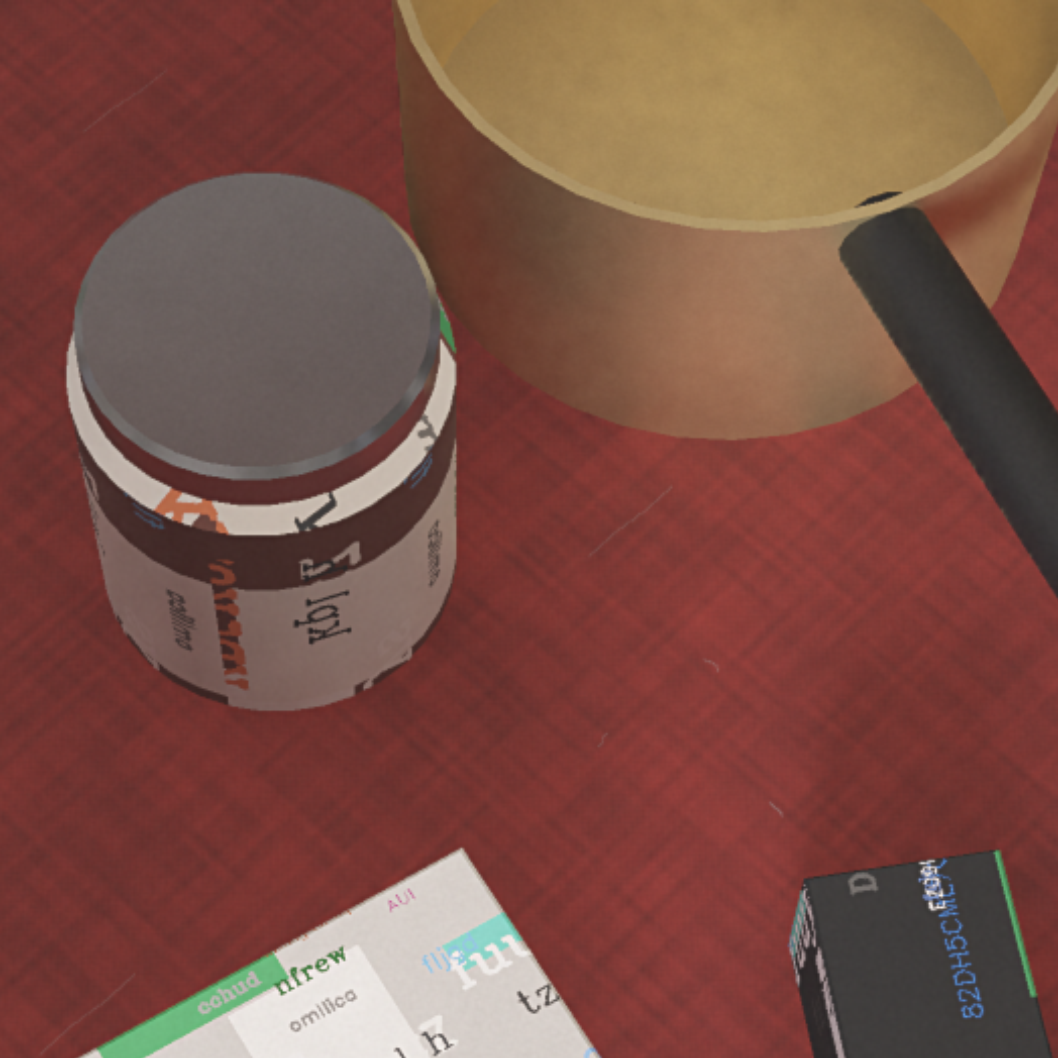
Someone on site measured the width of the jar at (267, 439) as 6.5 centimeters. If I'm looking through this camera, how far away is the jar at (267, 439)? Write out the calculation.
Actual size = 6.5 cm (from the question)
Endpoints: (77, 441), (455, 441)
Size in pixels = 455 - 77 = 378 px
Focal length: about 3280 px
Depth = focal length * actual size / size in pixels = 3280 * 6.5 / 378 = 56.4 cm
